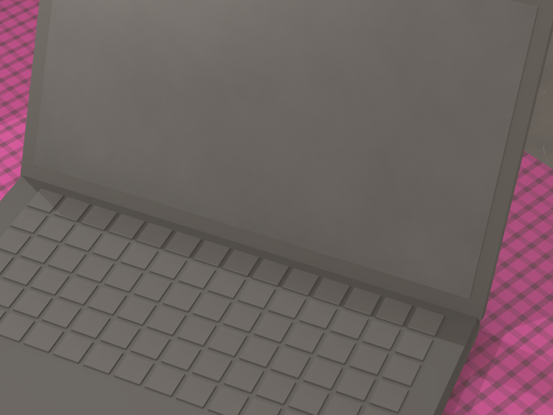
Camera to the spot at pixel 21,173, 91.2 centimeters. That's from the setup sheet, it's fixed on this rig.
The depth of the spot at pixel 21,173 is 91.2 centimeters.
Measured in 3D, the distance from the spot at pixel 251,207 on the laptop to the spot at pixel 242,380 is 12.2 centimeters.
